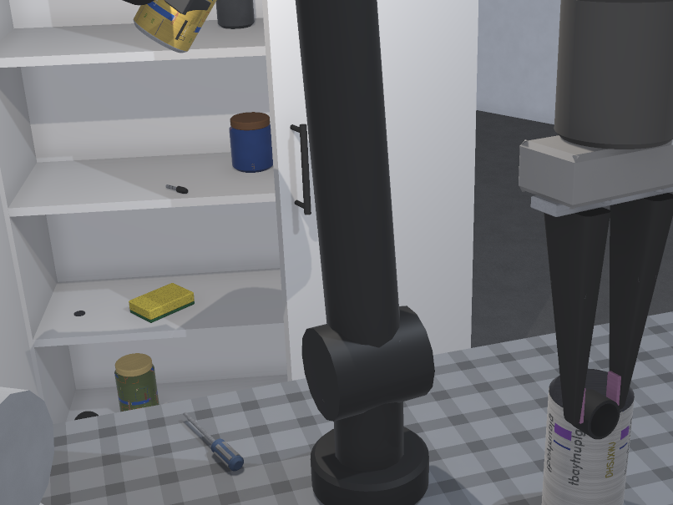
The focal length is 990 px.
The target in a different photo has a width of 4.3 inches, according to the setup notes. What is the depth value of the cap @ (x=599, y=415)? The camera is 21.2 inches from the cap @ (x=599, y=415).
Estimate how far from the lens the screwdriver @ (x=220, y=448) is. 35.5 inches.
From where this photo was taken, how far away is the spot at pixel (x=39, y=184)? Roughly 72.7 inches from the viewpoint.
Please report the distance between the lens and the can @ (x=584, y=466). About 30.1 inches.
